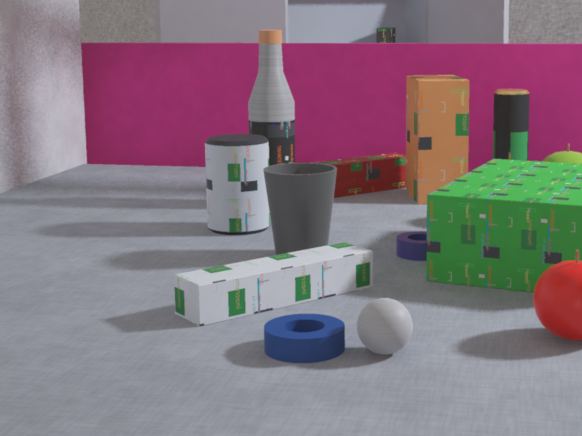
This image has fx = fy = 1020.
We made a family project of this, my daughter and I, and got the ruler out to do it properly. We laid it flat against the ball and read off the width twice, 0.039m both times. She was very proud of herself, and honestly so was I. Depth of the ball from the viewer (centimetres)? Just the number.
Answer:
70.7
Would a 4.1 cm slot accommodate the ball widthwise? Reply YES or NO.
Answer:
YES
